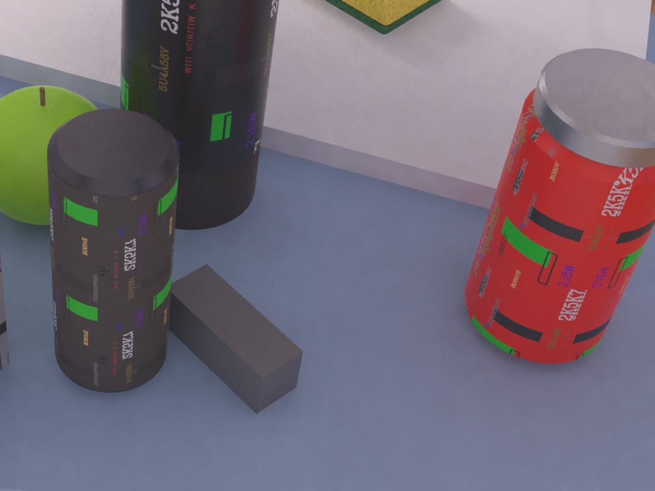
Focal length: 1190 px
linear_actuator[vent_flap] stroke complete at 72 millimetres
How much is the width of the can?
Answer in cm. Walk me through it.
Distance: about 51.0 cm
Opposite edges: (51, 250), (172, 250)
Span in the image = 172 - 51 = 121 px
Real span = distance * span in the image / focal length = 51.0 * 121 / 1190 = 5.2 cm
